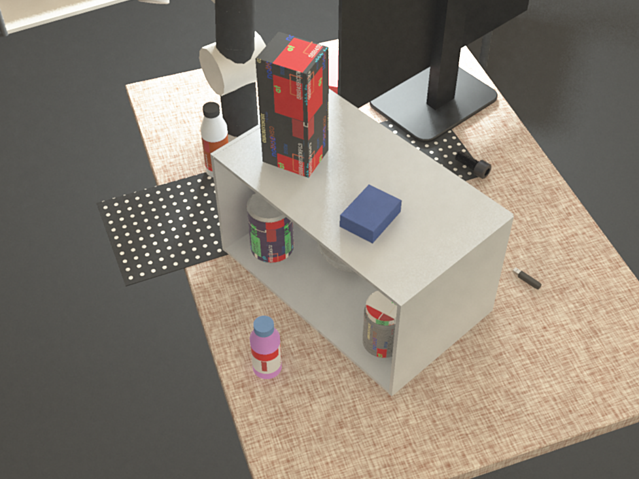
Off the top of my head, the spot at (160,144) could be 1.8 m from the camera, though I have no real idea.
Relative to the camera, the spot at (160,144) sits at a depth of 1.76 m.
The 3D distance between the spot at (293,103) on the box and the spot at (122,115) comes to 1.66 m.
